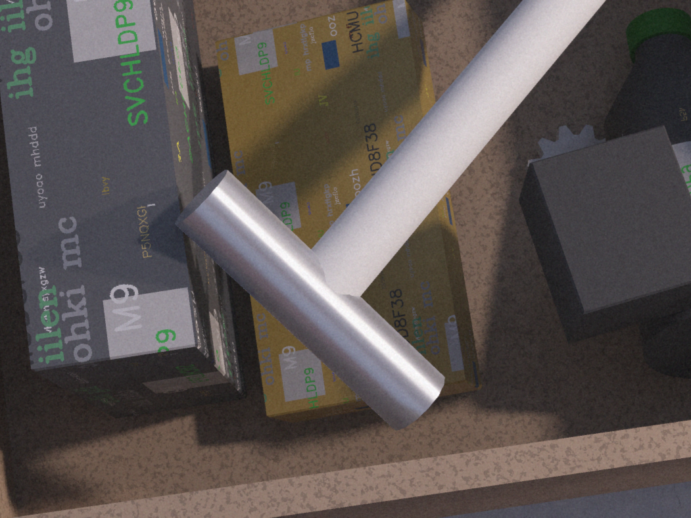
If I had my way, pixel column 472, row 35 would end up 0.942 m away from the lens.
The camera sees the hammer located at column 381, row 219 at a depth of 0.636 m.
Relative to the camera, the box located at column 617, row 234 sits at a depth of 0.666 m.
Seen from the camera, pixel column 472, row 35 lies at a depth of 0.824 m.
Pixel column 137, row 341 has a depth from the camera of 0.624 m.
